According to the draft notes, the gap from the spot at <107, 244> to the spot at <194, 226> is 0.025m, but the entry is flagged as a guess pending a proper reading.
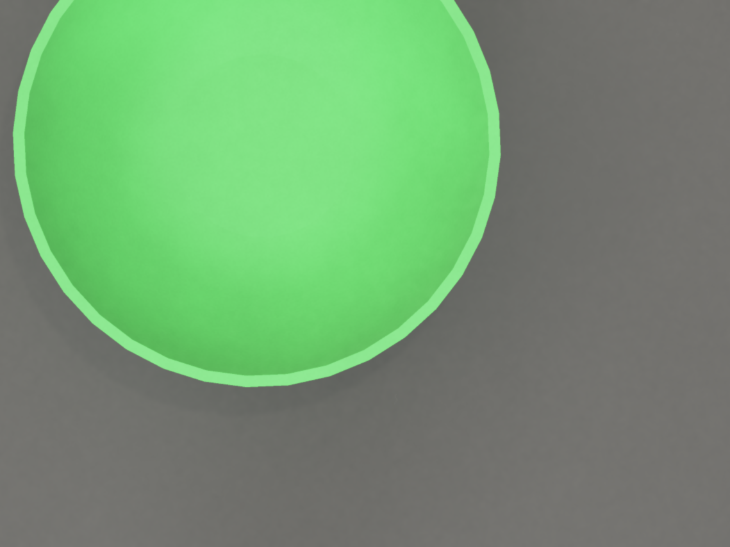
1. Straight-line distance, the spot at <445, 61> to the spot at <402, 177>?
around 0.039m
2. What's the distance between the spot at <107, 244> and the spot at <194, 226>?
around 0.029m
